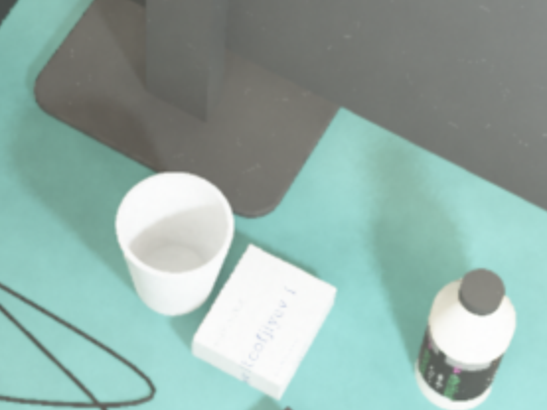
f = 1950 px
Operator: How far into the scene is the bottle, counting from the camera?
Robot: about 1.32 m
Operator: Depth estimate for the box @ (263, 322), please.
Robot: about 1.41 m
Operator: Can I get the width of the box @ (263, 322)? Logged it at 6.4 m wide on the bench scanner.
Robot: That 6.4 m doesn't fit this picture. I'd estimate 0.07 m.
